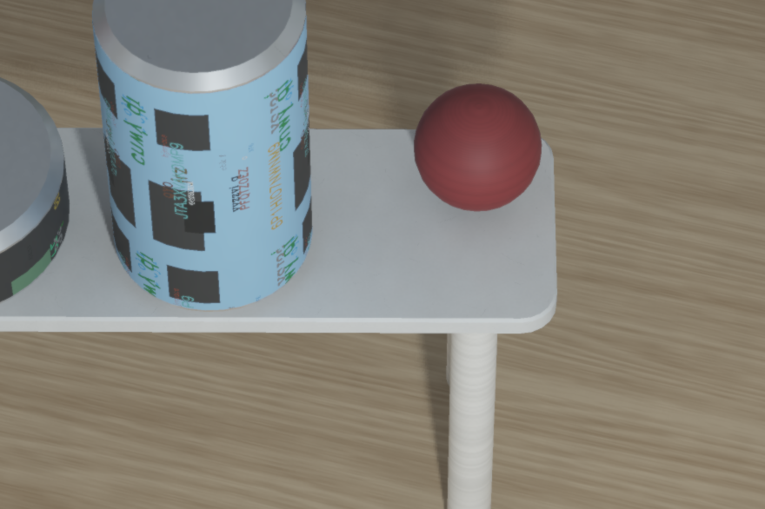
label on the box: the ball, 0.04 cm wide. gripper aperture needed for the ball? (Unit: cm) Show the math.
0.04 cm can't be right, so I'll go by the picture.
Depth ≈ 122.0 cm
Edge pixels: (414, 147), (541, 147)
Span in the image = 541 - 414 = 127 px
Focal length ≈ 3680 px
Physical span = depth × span in the image / focal length = 122.0 × 127 / 3680 = 4.2 cm
